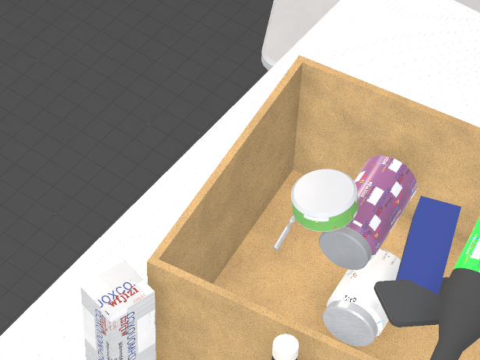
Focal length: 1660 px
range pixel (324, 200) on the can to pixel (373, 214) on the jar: 7 centimetres
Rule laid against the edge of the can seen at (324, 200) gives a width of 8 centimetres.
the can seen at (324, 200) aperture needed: 8 centimetres
